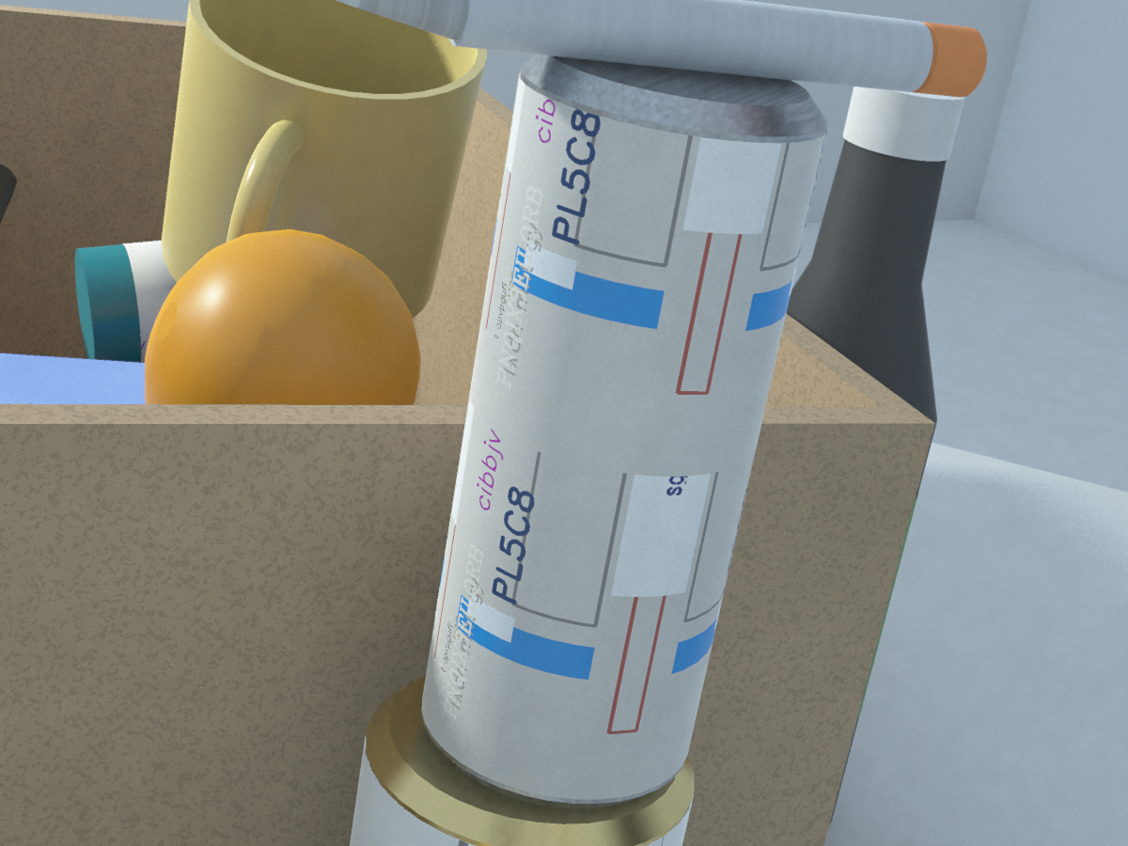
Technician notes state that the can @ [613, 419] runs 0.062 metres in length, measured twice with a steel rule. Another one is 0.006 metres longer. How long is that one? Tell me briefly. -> That comes to 0.068 metres.
